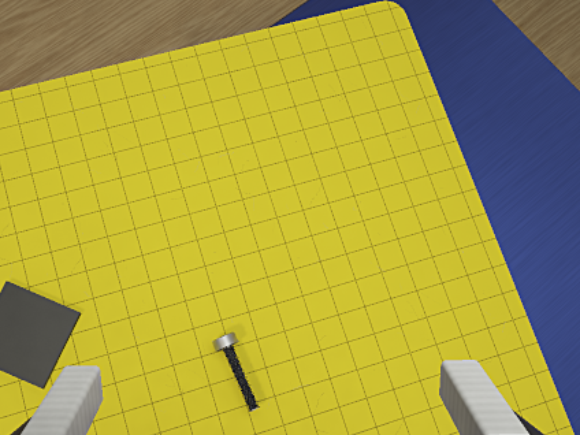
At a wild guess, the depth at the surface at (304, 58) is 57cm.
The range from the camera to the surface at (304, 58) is 46.4cm.
